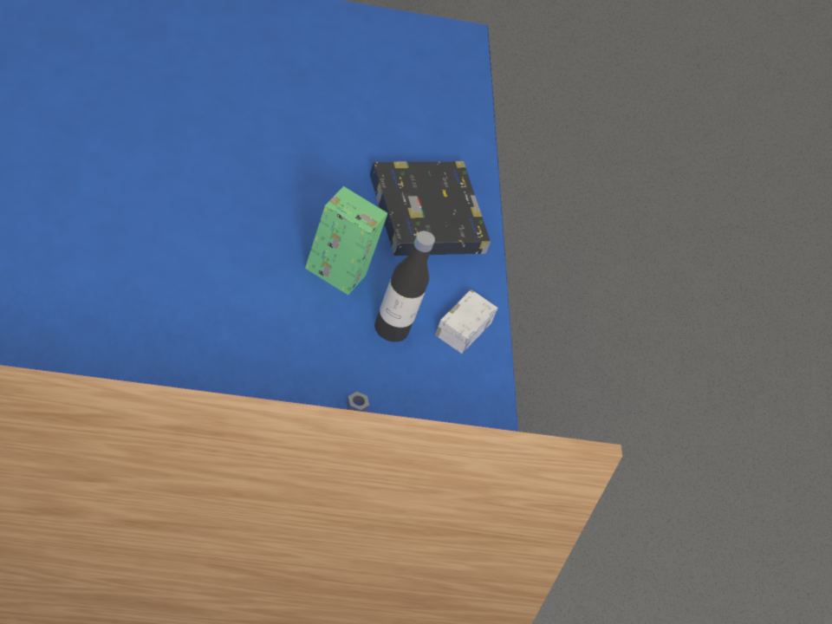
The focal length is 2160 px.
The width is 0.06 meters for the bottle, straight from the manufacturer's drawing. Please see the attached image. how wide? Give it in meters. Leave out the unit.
0.06
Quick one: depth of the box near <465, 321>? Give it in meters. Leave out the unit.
3.75
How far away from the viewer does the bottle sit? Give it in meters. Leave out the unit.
3.64
